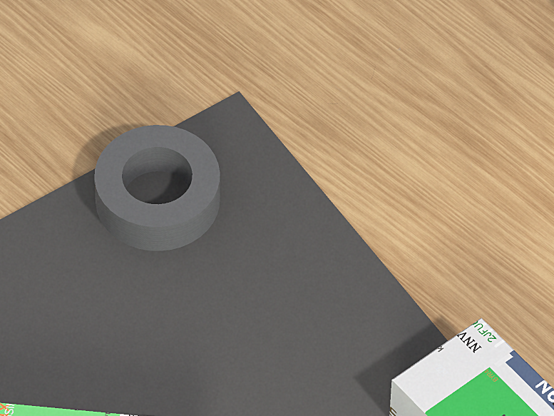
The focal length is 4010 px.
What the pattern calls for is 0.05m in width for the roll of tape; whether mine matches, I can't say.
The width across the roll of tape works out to 0.06m.
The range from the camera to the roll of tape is 1.8m.
